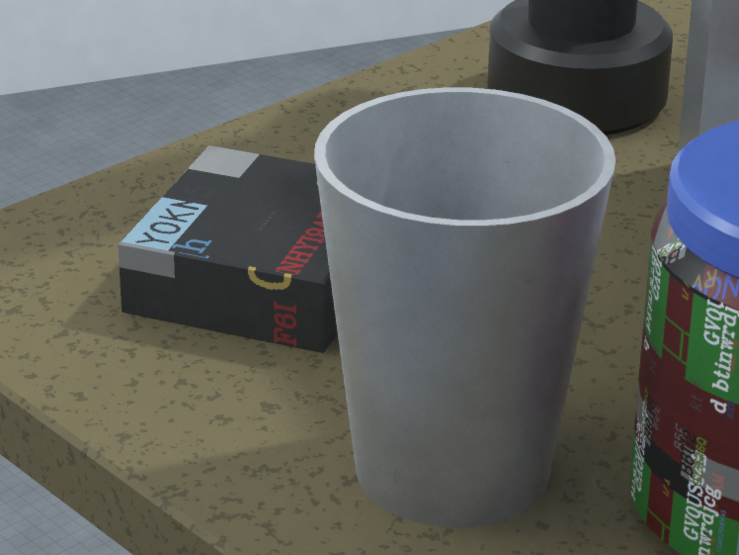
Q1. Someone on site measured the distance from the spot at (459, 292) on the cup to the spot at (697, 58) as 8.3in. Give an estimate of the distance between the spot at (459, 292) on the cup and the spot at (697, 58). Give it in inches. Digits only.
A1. 8.3

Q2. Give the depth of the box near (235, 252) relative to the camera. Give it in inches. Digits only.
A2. 23.4

